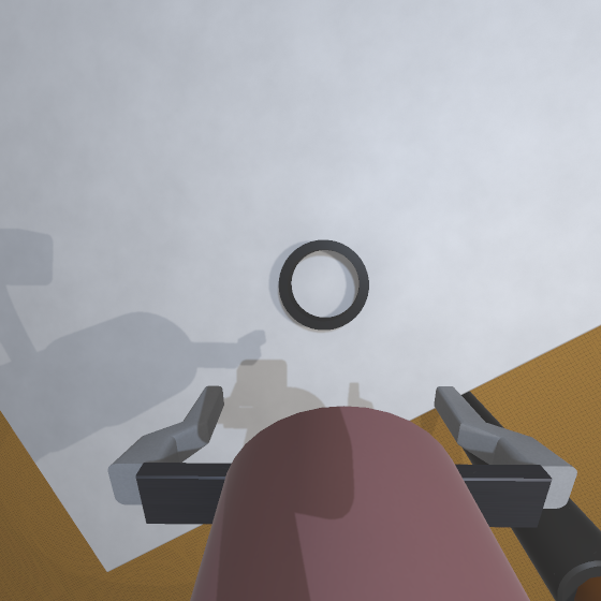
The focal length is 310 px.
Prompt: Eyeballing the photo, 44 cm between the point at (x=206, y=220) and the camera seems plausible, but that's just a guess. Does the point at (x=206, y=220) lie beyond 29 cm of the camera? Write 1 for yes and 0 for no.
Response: 1

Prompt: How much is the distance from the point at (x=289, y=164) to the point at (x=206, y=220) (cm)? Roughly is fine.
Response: 11 cm

